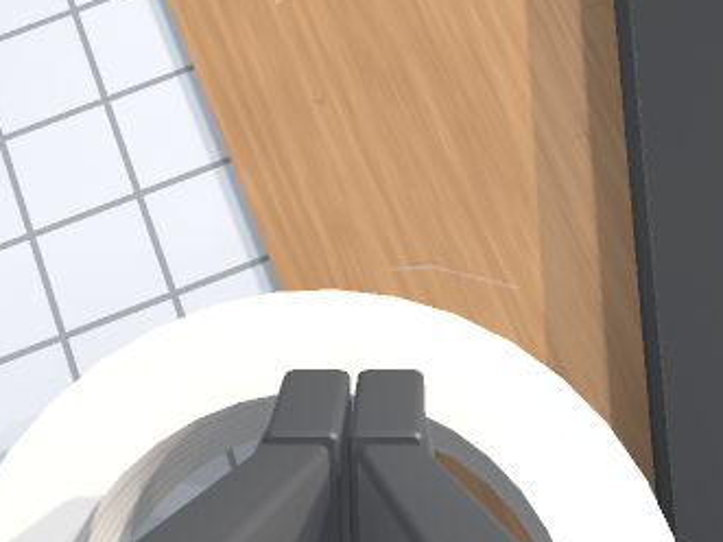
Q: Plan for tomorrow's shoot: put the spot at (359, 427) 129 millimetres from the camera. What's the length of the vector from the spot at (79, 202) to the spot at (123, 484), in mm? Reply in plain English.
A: My estimate is 62 millimetres.
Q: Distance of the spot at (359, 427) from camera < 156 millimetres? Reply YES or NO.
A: YES.
